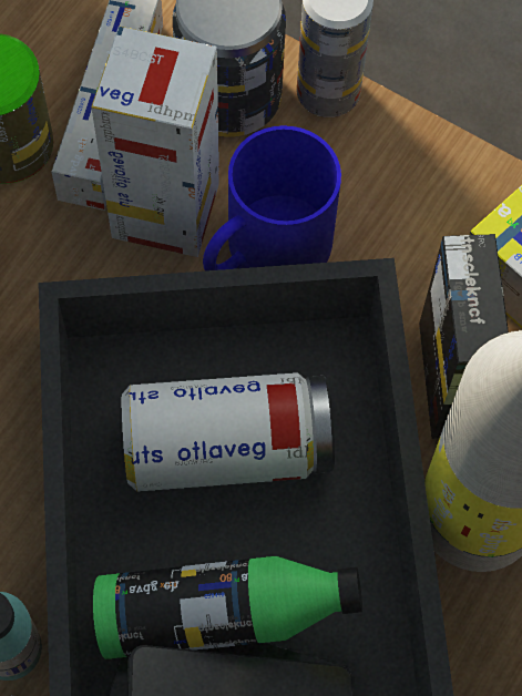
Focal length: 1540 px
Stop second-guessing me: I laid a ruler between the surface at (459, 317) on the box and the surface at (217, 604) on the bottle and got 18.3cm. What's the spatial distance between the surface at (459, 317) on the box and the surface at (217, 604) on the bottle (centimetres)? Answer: 18.3
